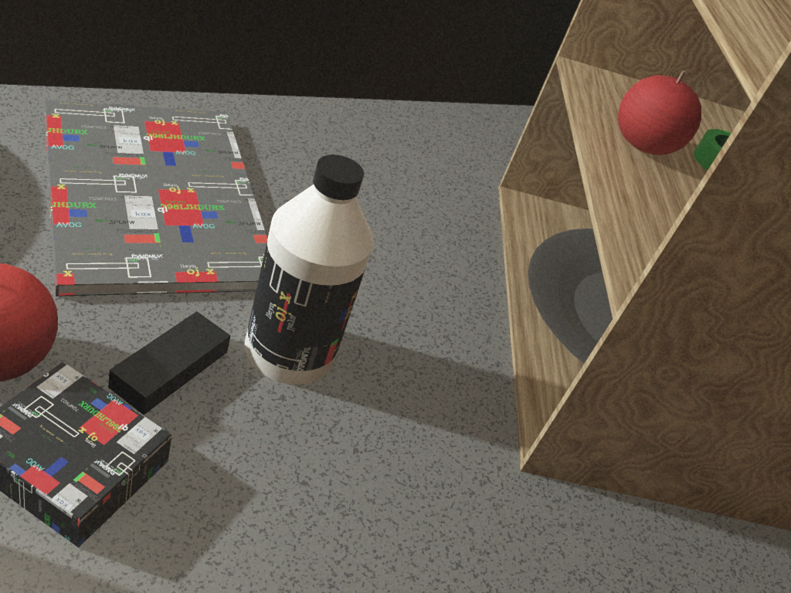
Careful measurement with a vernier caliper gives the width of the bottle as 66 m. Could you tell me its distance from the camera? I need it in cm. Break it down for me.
66 m can't be right, so I'll go by the picture.
Physical size ≈ 6.6 cm
Opposite edges: (264, 258), (361, 280)
Size in pixels = sqrt((361 - 264)^2 + (280 - 258)^2) = 99 px
Focal length ≈ 810 px
Depth = focal length * physical size / size in pixels = 810 * 6.6 / 99 = 54.0 cm
